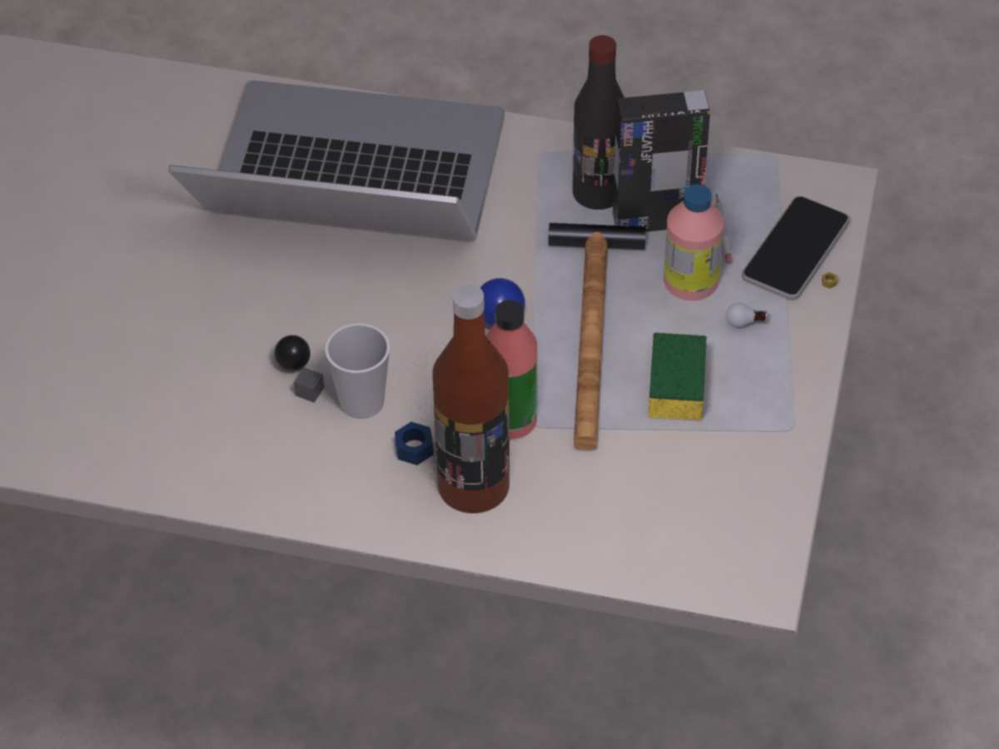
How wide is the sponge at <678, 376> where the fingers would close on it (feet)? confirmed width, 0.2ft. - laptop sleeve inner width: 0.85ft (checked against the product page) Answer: 0.2ft
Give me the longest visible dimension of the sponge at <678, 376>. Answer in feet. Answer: 0.3ft
